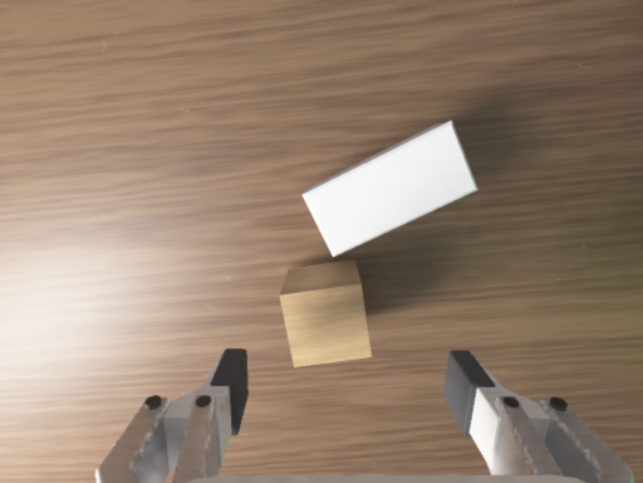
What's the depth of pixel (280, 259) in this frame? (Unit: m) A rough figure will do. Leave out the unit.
0.19

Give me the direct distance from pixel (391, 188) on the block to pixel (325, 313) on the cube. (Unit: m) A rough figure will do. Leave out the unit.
0.06

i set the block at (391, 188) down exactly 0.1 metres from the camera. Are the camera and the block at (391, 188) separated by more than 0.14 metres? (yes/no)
no

